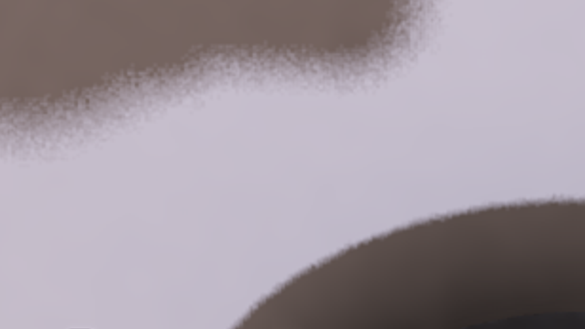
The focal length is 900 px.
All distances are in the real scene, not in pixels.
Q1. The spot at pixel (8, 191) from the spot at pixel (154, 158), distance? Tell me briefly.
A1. Around 38mm.

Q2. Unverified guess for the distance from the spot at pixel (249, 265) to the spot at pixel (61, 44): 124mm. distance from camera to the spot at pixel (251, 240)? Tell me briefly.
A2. Around 231mm.

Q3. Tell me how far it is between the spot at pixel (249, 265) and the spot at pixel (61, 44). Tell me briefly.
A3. Looks like 80mm.

